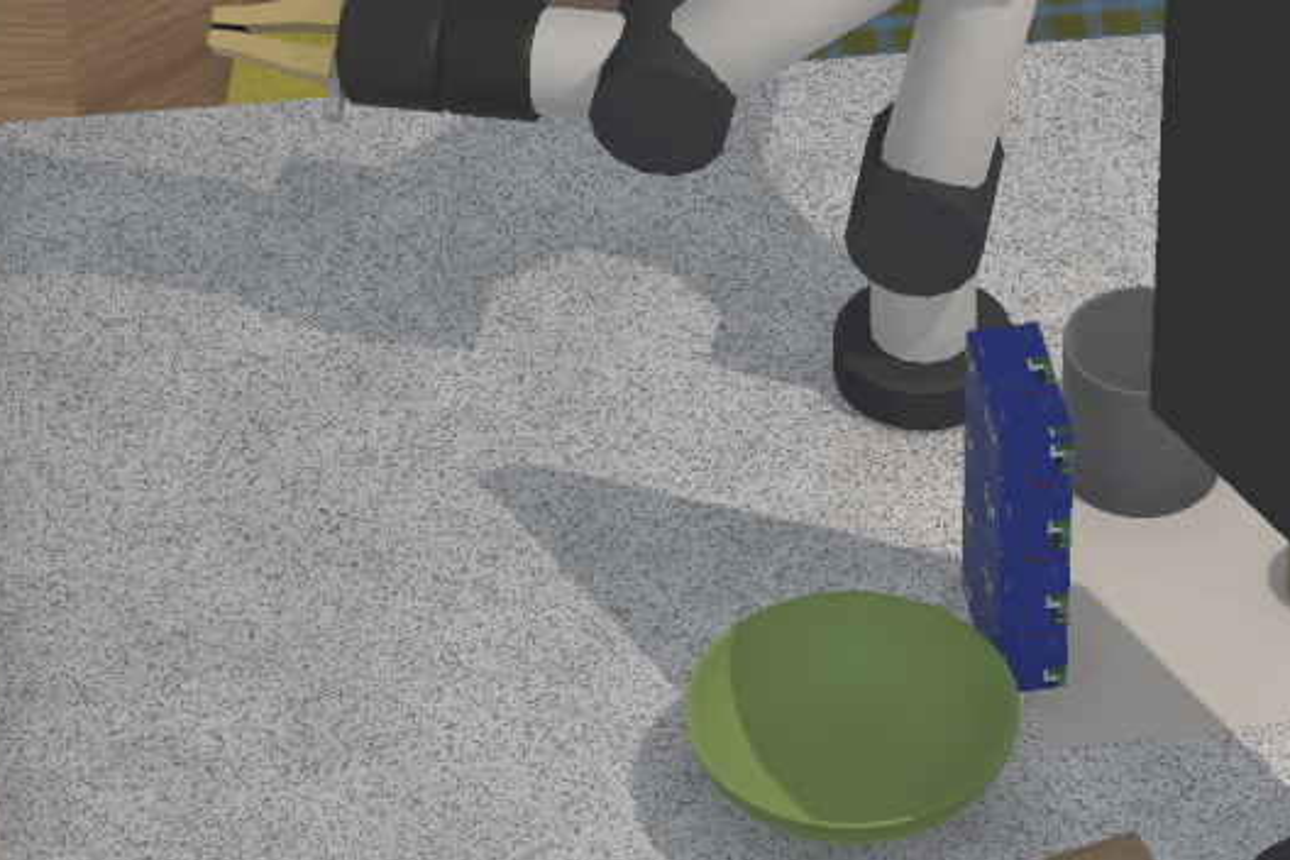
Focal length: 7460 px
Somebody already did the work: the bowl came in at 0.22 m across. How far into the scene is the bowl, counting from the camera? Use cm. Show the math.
True size = 22.0 cm (from the question)
Endpoints: (685, 718), (1017, 718)
Size in pixels = 1017 - 685 = 332 px
Depth = focal length * true size / size in pixels = 7460 * 22.0 / 332 = 494.3 cm
